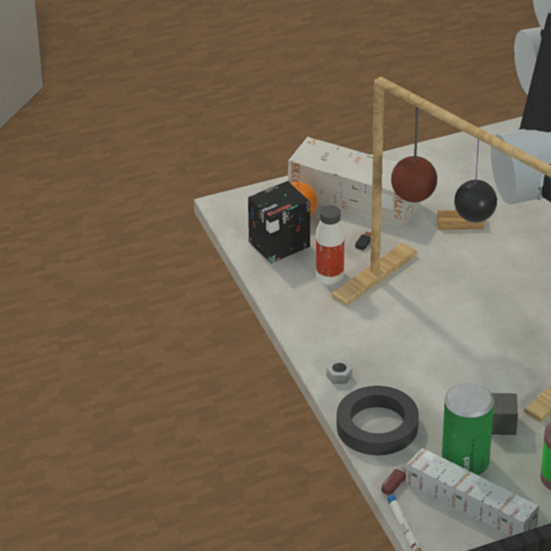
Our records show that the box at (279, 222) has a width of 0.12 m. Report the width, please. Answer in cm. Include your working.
Actual span = 12.0 cm (your figure)
Answer: 12.0 cm
